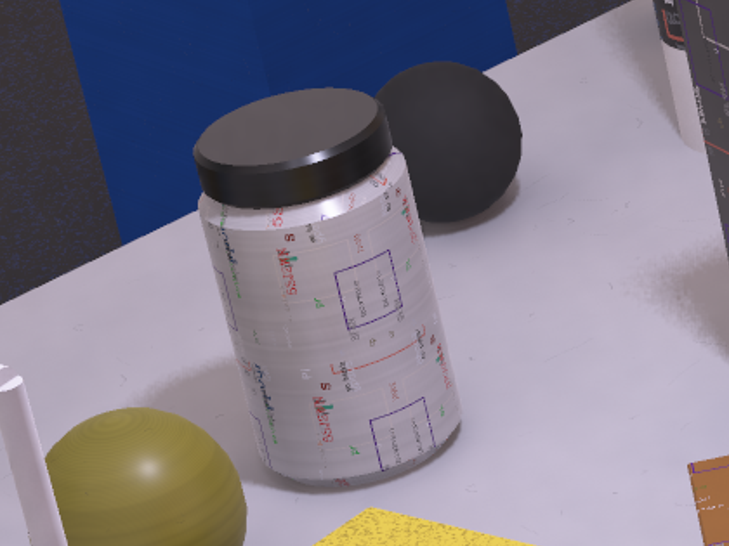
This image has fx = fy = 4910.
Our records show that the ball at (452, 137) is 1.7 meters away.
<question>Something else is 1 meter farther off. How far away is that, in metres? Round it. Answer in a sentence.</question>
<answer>That would be 2.7 meters.</answer>
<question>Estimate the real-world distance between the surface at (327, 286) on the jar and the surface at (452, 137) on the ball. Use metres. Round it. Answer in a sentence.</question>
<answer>I get 0.2 meters.</answer>
